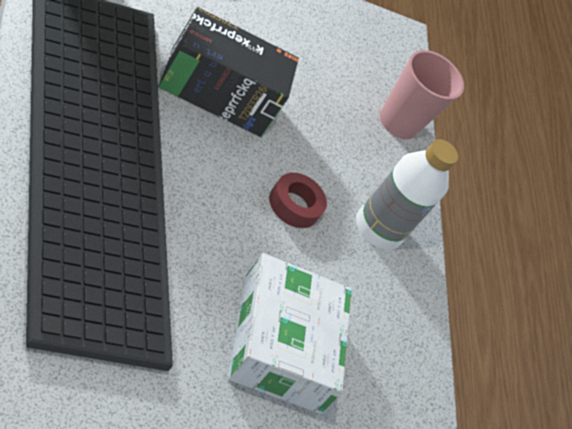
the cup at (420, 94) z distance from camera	1.53m
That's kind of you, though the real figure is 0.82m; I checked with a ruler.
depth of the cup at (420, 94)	0.82m
